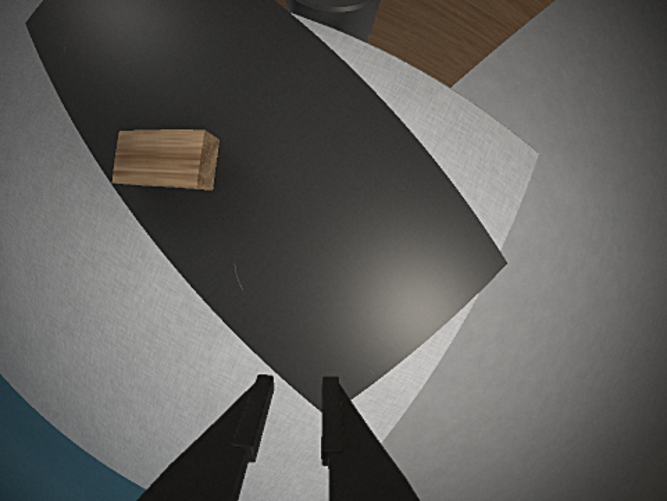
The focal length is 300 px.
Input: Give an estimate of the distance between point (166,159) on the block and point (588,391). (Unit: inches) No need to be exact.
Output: 71
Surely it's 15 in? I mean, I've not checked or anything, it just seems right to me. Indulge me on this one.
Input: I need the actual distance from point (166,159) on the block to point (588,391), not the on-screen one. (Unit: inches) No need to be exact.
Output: 71
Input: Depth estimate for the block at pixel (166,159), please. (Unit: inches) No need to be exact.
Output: 7
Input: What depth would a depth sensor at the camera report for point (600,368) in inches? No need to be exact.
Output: 40
